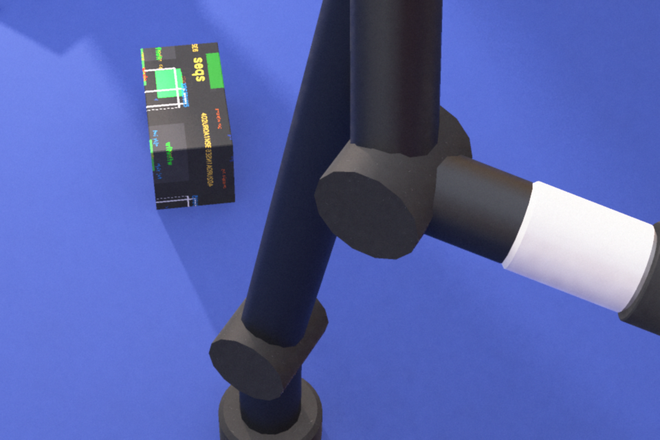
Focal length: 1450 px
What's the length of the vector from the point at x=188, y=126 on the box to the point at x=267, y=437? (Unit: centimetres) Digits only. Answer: 30.4
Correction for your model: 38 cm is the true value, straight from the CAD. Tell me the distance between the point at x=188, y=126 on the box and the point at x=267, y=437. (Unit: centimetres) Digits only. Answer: 38
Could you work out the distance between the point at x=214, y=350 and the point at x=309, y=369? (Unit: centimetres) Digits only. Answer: 21.1
